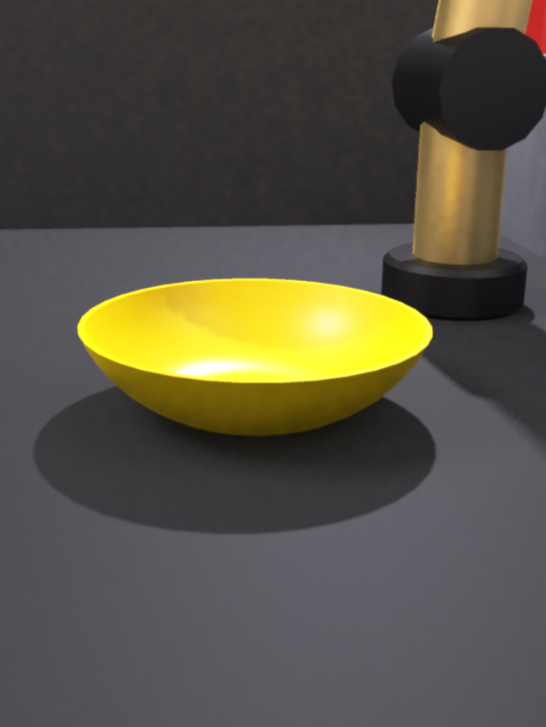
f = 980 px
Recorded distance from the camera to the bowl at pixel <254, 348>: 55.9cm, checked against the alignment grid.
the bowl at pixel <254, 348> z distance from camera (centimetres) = 55.9
